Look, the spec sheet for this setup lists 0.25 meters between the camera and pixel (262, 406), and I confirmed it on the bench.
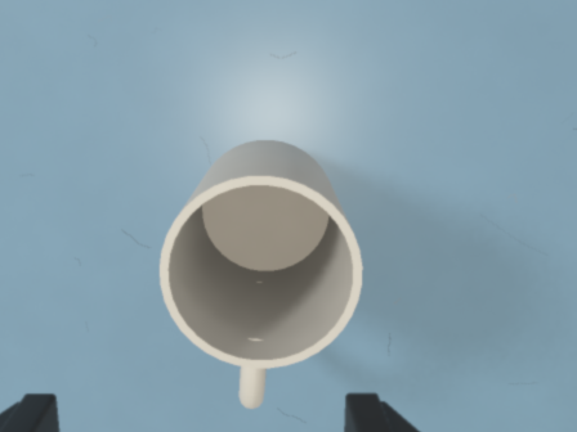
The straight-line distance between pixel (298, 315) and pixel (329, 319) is 0.02 meters.
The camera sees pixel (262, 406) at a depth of 0.25 meters.
